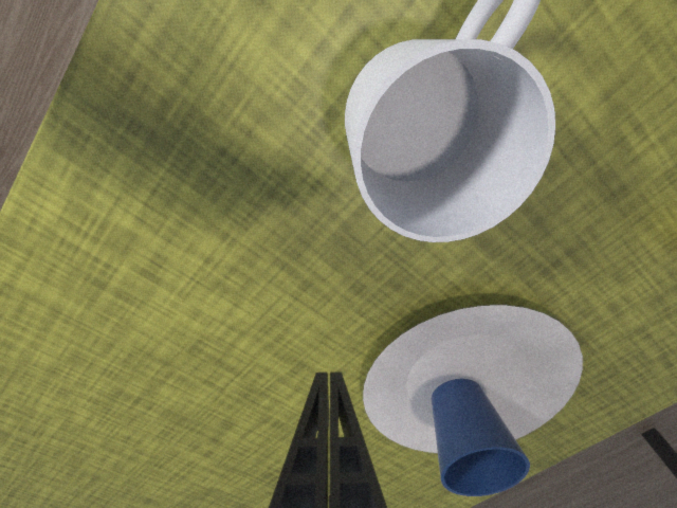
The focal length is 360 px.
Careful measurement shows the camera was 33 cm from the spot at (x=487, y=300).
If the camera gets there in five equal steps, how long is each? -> That comes to 6.6 cm.
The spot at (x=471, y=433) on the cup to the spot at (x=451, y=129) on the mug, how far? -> I get 25.2 cm.
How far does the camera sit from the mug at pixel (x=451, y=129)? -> It's 24.9 cm away.
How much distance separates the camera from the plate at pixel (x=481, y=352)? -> Depth: 35.8 cm.
